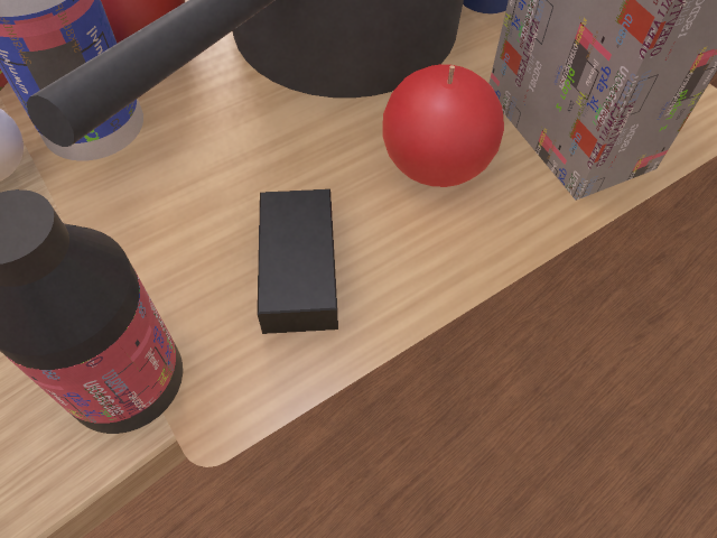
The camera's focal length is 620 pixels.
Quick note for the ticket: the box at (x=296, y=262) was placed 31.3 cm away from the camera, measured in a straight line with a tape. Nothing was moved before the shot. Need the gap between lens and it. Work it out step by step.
Distance from the camera = 31.3 cm, as given
So the depth is 31.3 cm.
